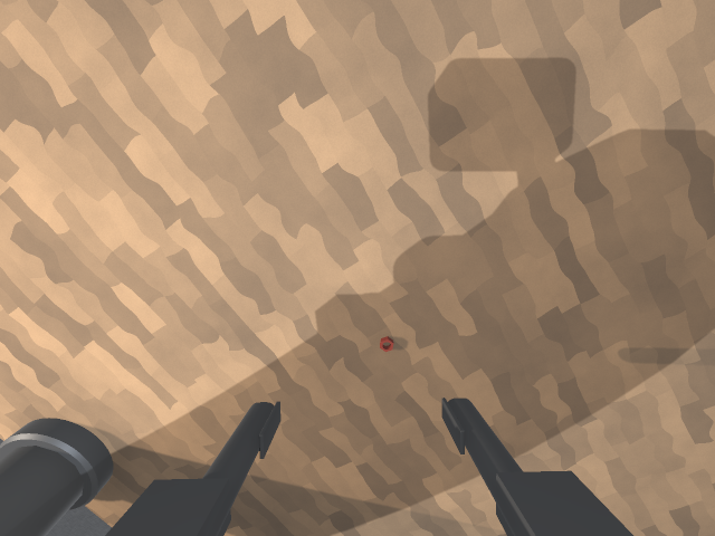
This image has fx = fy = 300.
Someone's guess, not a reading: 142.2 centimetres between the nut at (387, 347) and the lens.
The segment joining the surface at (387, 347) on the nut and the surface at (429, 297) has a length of 5.1 centimetres.
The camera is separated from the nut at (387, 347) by 23.4 centimetres.
